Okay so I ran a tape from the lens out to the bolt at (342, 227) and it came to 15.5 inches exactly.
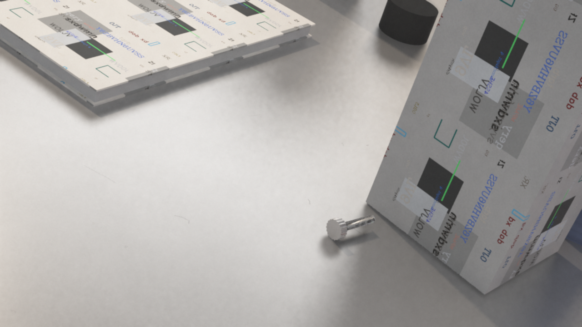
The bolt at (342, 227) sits 15.5 inches from the camera.
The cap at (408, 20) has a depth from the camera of 23.7 inches.
